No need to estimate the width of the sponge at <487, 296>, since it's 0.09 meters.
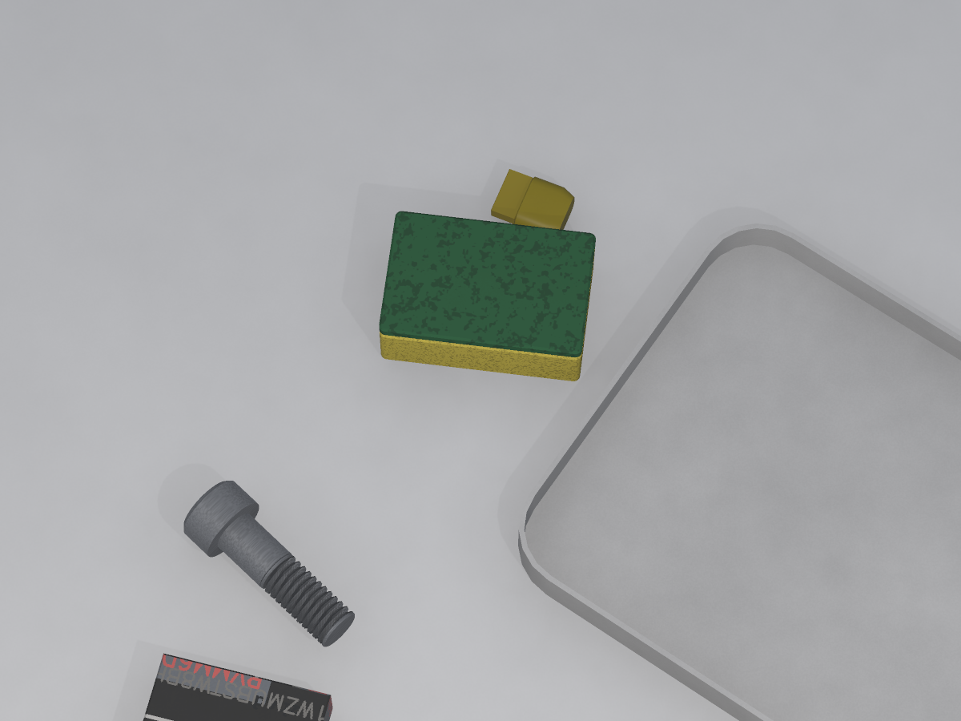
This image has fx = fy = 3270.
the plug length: 0.03 meters
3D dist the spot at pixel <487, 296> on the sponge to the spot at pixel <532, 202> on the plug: 0.06 meters
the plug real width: 0.02 meters
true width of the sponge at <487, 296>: 0.09 meters
